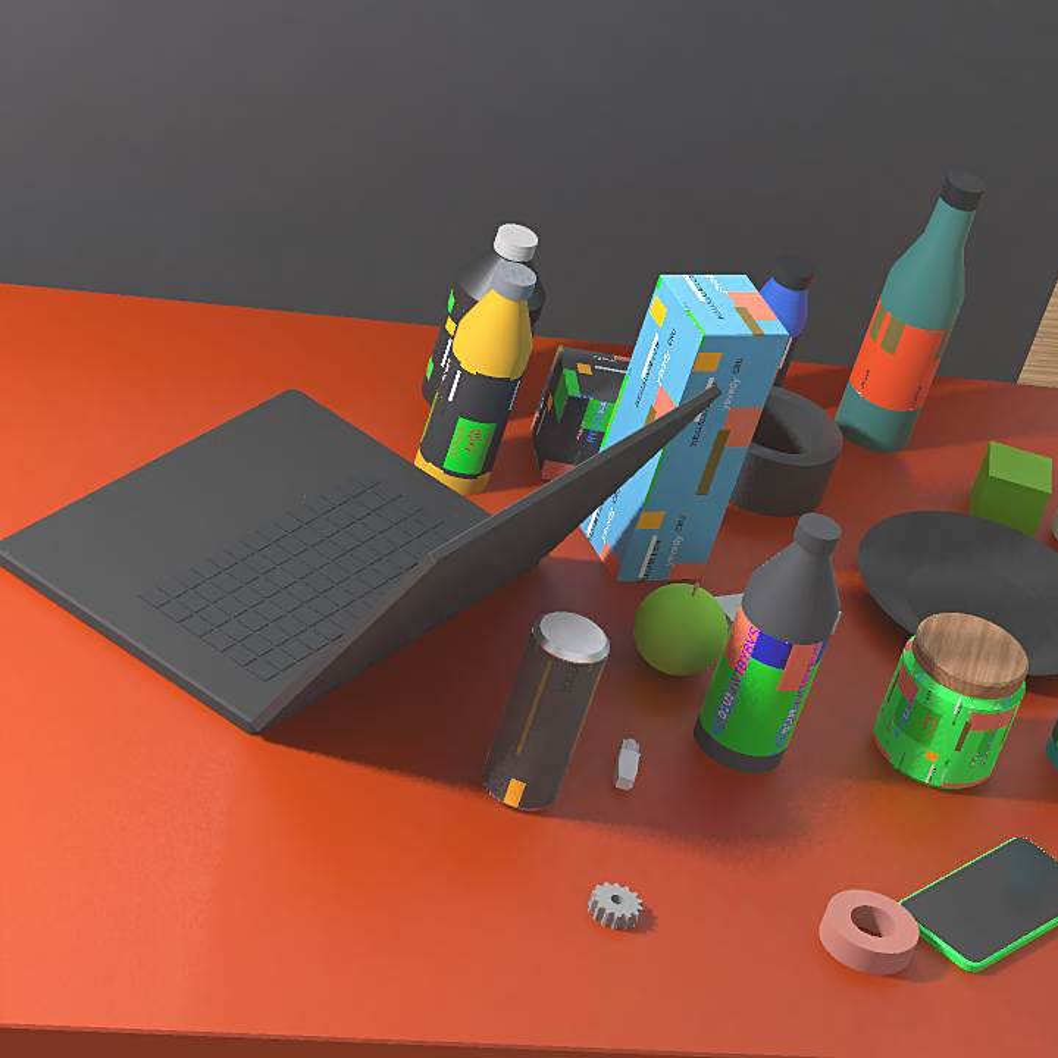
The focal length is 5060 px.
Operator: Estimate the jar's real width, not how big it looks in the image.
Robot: 0.09 m
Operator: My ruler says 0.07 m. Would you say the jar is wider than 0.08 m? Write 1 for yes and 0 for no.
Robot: 0
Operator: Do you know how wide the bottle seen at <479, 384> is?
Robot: 0.04 m
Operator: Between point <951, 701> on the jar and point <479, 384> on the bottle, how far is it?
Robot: 0.33 m
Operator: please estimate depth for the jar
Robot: 2.79 m
